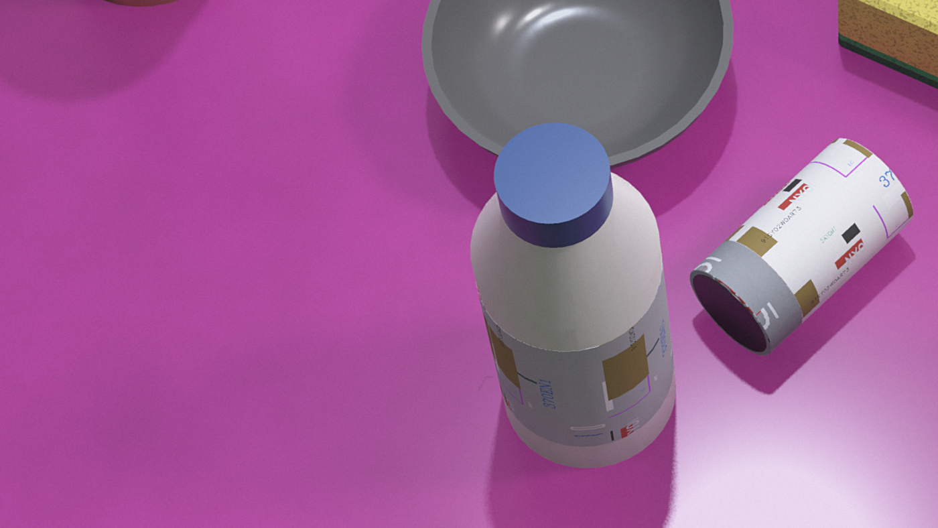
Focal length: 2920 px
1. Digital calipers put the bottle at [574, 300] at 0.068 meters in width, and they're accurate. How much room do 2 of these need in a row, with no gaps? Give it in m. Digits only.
0.136
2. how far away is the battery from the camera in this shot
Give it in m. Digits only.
1.147
